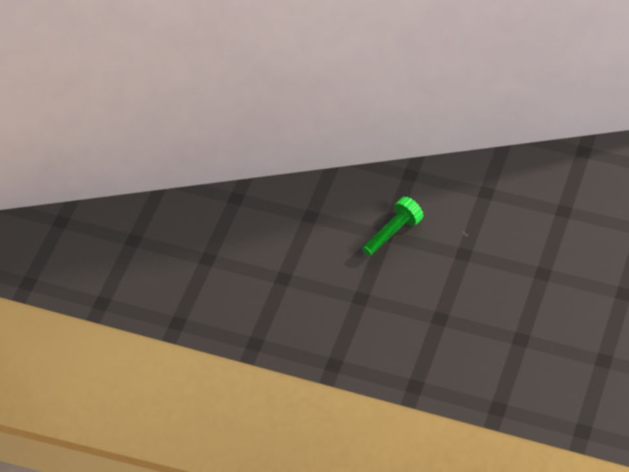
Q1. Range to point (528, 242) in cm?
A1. 73.1 cm.

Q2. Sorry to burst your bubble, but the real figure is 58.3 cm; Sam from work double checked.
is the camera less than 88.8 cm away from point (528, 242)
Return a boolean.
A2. True

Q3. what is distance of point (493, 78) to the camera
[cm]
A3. 58 cm.

